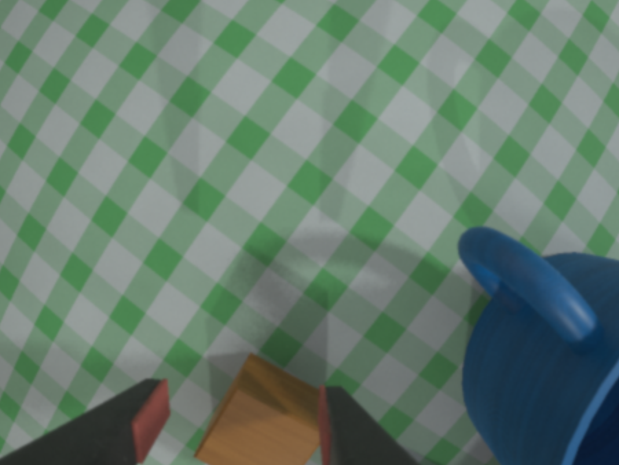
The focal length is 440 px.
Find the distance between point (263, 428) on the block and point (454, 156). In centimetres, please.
11.1
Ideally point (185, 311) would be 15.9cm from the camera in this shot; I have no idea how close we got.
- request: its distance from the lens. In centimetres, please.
15.3
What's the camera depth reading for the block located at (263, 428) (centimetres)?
12.3
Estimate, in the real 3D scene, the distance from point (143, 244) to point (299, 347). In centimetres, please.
6.7
